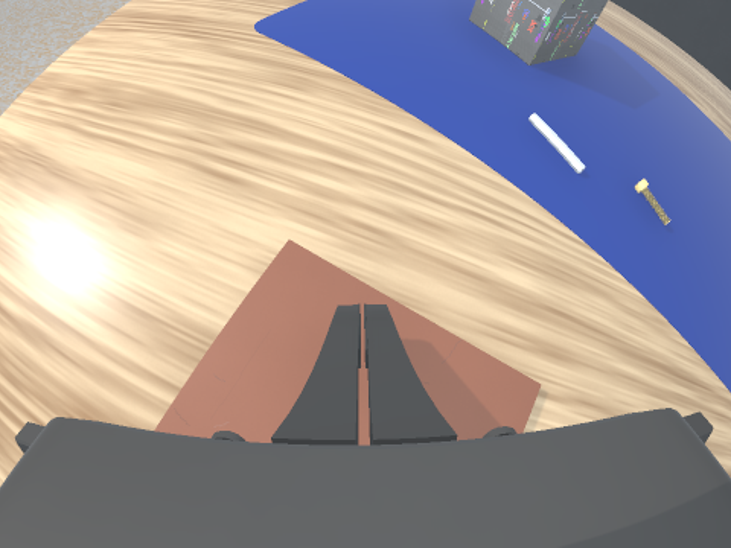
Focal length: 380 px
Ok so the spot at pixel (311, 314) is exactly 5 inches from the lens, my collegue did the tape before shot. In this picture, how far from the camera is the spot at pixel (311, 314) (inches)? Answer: 5
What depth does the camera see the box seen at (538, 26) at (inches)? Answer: 7.8
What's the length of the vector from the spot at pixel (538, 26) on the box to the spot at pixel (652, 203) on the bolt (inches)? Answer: 5.4
